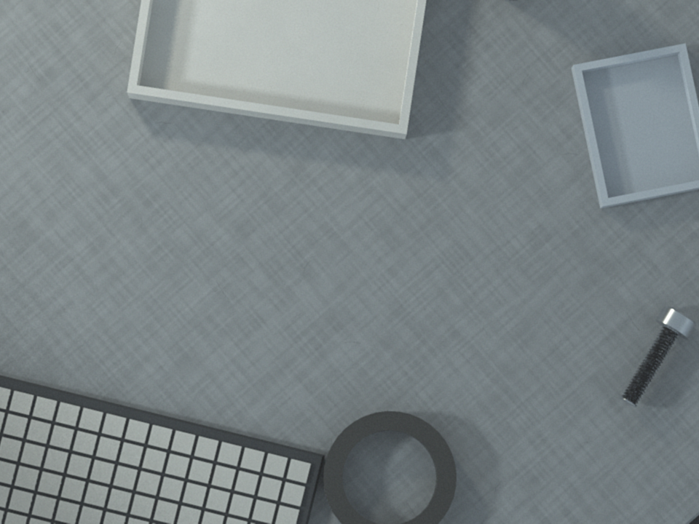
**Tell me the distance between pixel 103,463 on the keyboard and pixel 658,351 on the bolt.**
0.45 m

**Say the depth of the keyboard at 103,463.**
2.2 m

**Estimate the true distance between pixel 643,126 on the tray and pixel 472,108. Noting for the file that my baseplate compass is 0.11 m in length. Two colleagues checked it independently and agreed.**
0.14 m

